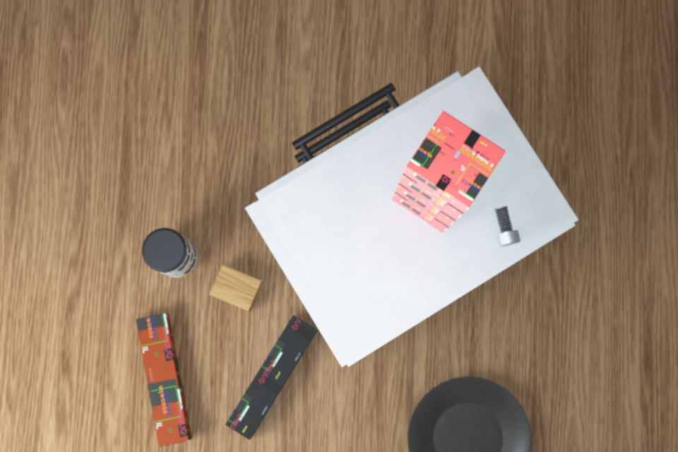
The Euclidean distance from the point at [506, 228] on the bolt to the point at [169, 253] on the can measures 55 centimeters.
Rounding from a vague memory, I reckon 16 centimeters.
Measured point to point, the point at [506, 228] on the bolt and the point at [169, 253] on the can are 55 centimeters apart.
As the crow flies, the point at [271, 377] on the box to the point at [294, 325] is 9 centimeters.
